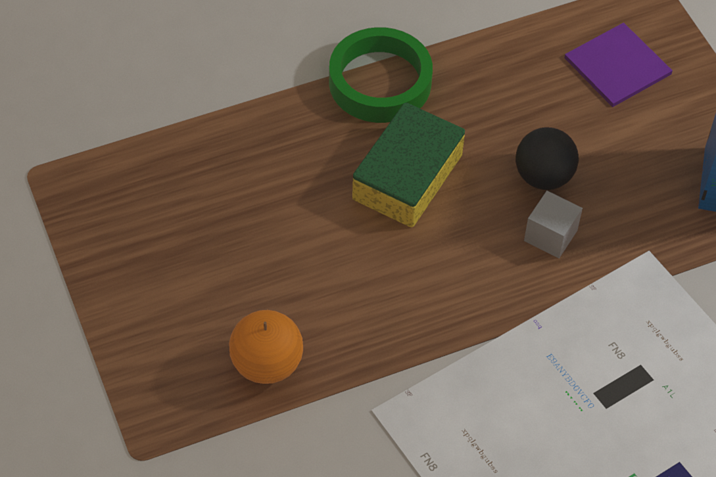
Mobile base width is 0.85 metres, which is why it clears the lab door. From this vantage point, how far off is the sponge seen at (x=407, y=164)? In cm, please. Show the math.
Physical span ≈ 10.4 cm
Edge pixels: (376, 210), (439, 118)
Span in pixels = √((439 − 376)² + (210 − 118)²) = 112 px
Focal length ≈ 1700 px
Distance = focal length × physical span ÷ span in pixels = 1700 × 10.4 ÷ 112 = 157.9 cm
